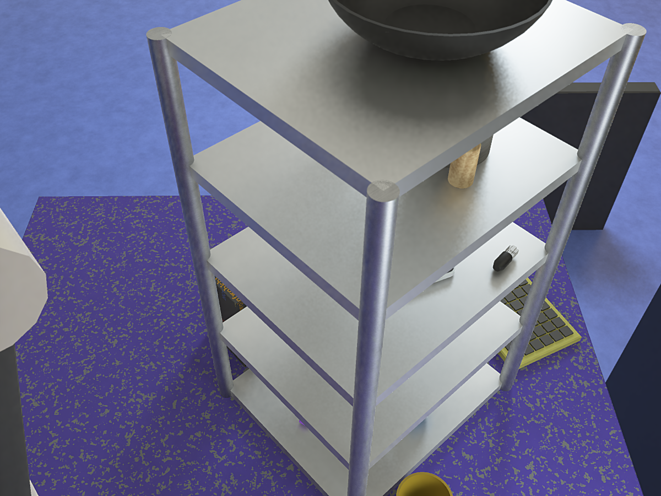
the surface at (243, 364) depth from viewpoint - 40.8 in
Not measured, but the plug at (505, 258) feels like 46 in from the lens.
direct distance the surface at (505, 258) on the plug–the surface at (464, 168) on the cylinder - 6.7 in
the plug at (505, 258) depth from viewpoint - 30.6 in
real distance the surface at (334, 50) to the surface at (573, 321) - 28.2 in
